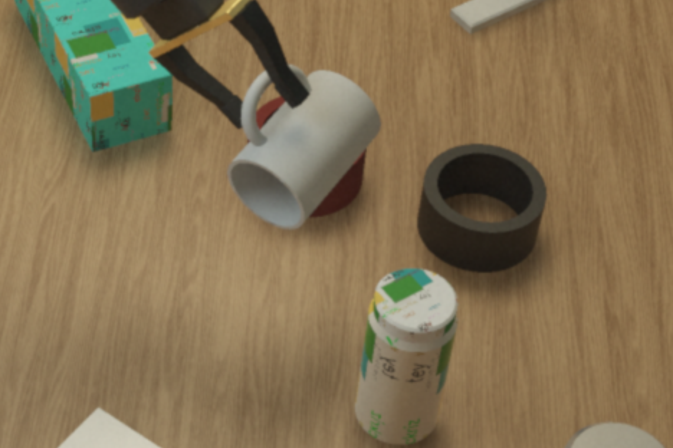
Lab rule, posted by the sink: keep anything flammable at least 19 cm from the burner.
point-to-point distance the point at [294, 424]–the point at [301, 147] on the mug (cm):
21
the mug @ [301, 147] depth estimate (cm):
111
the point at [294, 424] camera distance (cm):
119
